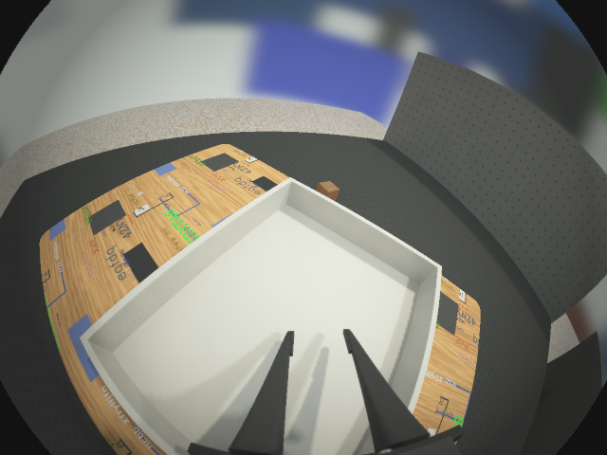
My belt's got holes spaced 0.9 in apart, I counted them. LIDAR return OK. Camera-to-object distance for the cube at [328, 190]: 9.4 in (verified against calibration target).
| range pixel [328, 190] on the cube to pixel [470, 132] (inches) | 15.6 |
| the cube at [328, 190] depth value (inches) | 9.4 |
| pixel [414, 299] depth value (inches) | 6.9 |
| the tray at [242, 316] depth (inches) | 5.2 |
